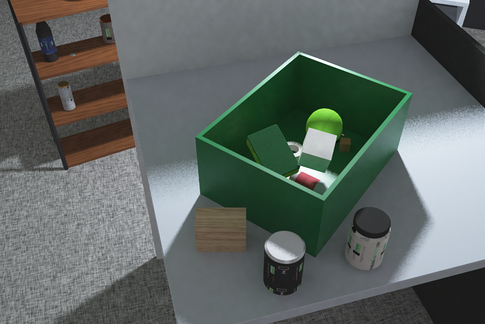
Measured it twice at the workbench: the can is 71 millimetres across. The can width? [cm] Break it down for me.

Physical size ~ 7.1 cm (your figure)
No estimate is needed, so the answer is 7.1 cm.
